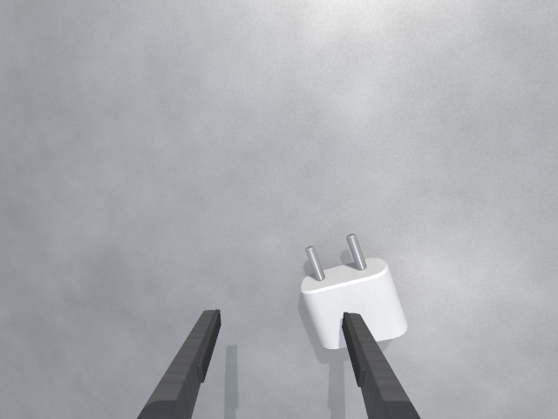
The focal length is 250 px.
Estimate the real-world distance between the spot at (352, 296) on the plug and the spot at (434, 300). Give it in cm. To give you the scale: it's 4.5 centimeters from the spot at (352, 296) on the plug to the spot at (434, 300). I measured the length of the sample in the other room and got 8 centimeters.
4.5 centimeters.
